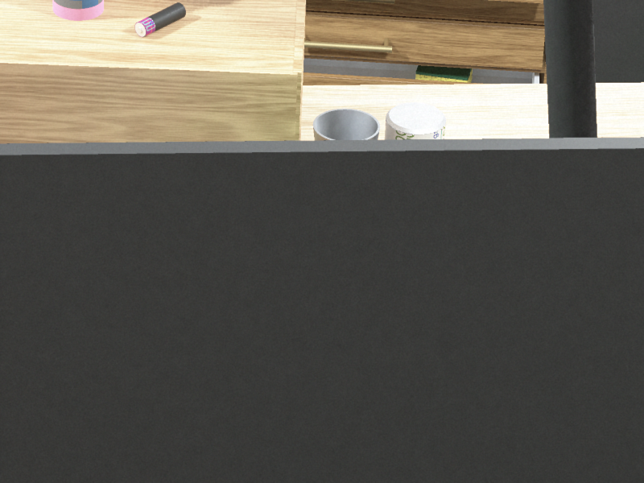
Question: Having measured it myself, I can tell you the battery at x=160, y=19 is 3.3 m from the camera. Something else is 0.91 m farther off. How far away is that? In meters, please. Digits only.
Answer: 4.21

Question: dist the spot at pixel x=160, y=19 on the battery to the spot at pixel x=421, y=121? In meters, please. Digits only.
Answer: 0.43

